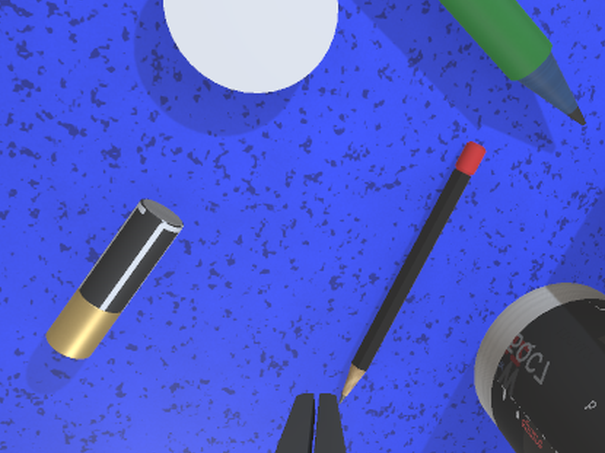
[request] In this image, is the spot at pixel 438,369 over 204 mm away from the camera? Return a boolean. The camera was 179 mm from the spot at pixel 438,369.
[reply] False
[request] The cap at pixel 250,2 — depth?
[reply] Seen from the camera, the cap at pixel 250,2 lies at a depth of 131 mm.
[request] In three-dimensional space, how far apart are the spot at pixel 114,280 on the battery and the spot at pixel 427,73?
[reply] The Euclidean distance from the spot at pixel 114,280 on the battery to the spot at pixel 427,73 measures 95 mm.
